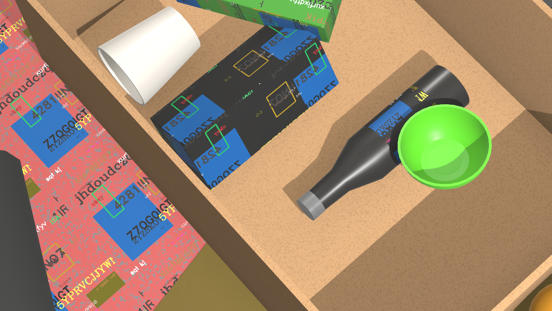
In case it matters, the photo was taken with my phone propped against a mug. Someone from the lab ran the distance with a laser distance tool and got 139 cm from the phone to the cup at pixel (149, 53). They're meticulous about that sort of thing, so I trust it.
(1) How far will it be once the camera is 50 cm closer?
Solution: 89 cm
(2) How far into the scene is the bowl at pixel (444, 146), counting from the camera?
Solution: 138.8 cm
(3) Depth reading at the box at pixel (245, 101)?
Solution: 134.9 cm
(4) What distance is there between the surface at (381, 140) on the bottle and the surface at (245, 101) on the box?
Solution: 16.1 cm
